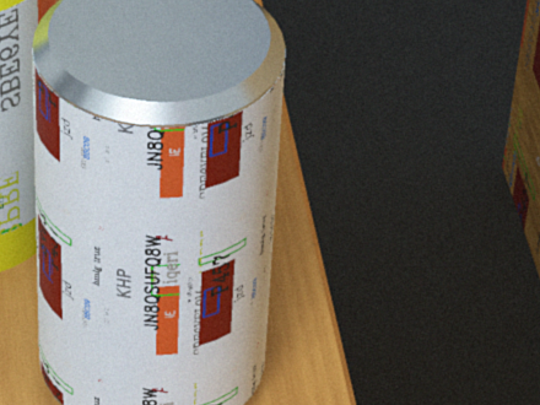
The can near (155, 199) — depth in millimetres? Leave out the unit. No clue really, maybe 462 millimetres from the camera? 588
